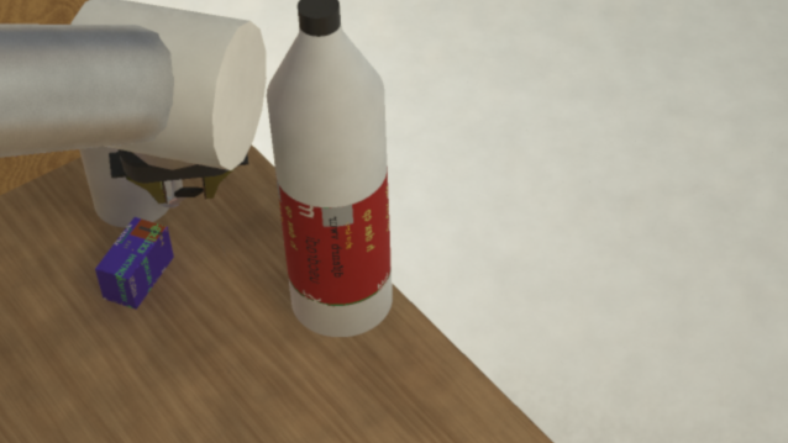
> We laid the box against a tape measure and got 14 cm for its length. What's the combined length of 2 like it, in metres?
0.28 m
